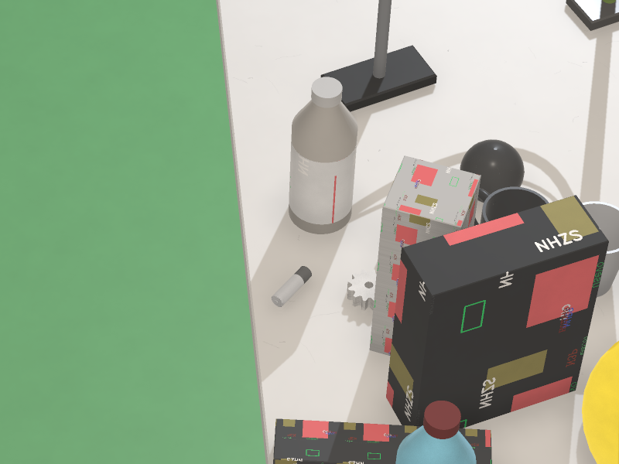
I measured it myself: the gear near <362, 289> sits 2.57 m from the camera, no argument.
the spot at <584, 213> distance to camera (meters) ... 2.31
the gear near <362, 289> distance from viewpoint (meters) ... 2.57
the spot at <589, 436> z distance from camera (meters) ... 2.41
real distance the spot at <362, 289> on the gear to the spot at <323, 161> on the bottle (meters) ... 0.18
